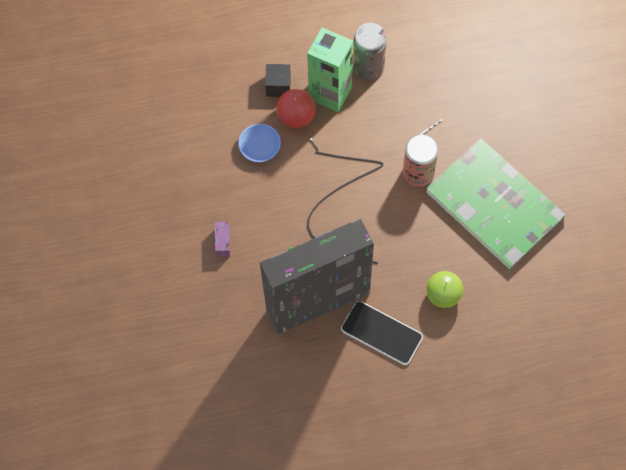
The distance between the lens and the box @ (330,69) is 2.72m.
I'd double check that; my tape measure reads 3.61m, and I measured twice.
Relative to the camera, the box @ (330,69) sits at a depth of 3.61m.
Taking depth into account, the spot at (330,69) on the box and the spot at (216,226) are 0.52m apart.
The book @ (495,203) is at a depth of 3.68m.
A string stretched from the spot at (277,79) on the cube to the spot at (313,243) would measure 0.69m.
